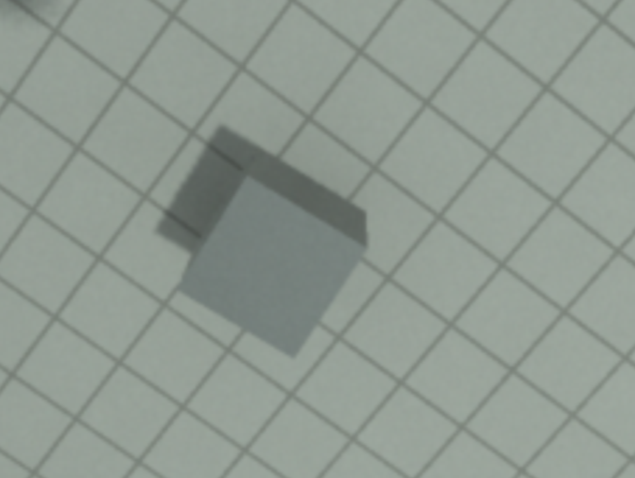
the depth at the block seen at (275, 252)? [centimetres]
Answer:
~25.6 cm
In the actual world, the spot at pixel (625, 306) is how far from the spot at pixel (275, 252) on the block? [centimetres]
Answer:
~9 cm
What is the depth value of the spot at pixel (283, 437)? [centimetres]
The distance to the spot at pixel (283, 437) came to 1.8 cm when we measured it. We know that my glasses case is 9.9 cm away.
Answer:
I think there's been a mix-up: it looks like 30.1 cm, not 1.8 cm.
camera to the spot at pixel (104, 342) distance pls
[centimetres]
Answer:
~29.5 cm
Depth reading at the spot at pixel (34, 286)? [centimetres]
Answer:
~29.2 cm
